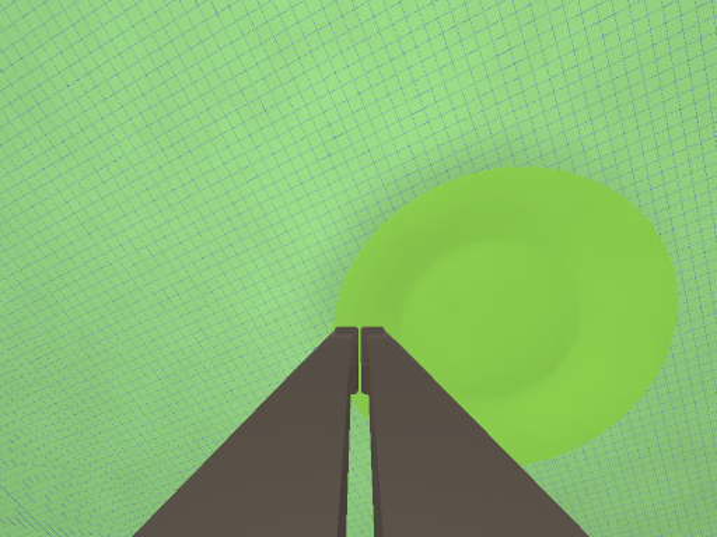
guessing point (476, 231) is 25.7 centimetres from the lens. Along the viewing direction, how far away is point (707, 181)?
approx. 21.3 centimetres

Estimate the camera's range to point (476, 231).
approx. 22.1 centimetres

